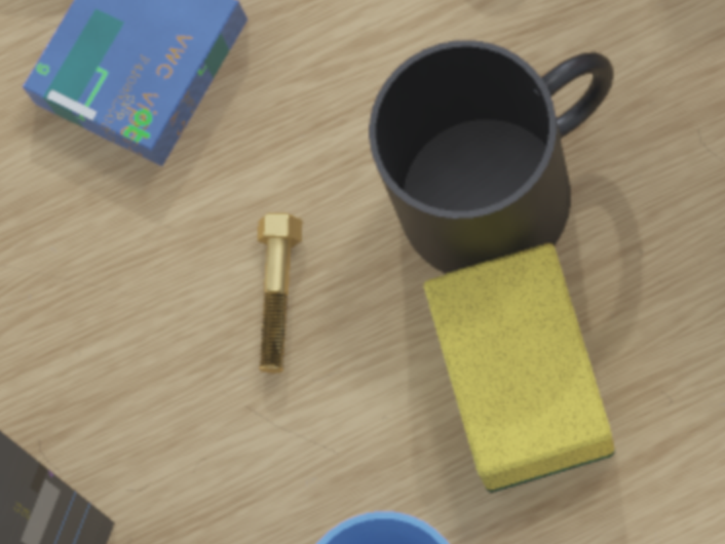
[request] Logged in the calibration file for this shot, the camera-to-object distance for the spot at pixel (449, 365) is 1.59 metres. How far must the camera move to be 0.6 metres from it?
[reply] 0.99 metres
